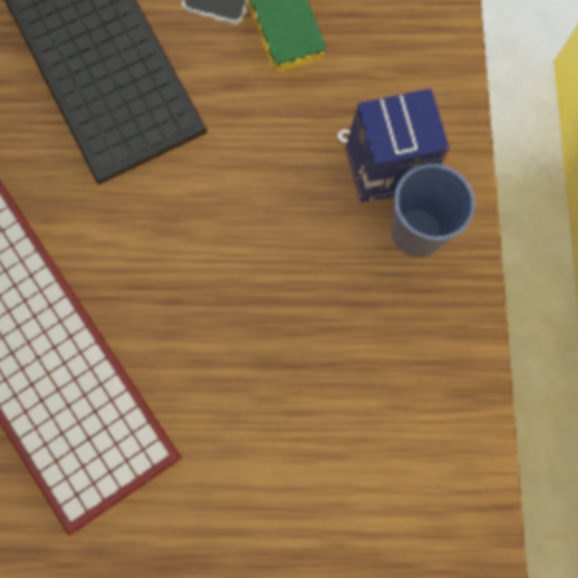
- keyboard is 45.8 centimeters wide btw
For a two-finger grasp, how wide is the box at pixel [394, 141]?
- 7.8 centimeters.
